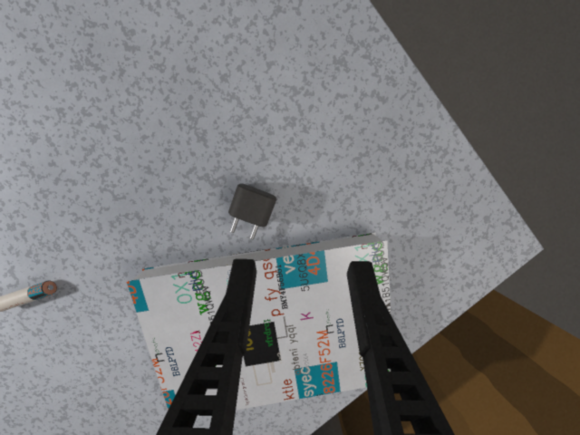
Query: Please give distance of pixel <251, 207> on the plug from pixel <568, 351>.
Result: The distance is about 0.55 m.
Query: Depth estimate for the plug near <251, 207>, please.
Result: About 0.205 m from the camera.
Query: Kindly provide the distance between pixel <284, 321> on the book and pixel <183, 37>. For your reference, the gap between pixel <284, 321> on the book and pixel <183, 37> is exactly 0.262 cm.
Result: That 0.262 cm doesn't fit this picture. I'd estimate 0.262 m.
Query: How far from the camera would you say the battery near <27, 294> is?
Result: 0.222 m, roughly.
